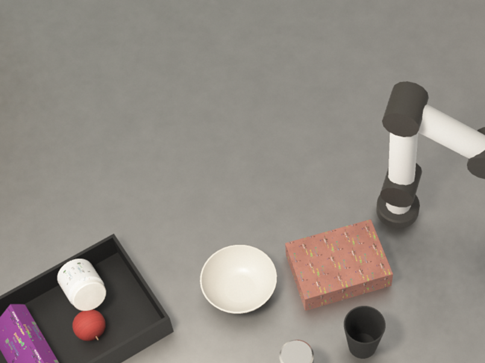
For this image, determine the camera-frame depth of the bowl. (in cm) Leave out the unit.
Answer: 235
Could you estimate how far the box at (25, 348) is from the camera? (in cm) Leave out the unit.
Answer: 219
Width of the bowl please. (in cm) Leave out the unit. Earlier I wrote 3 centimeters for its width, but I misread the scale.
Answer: 17
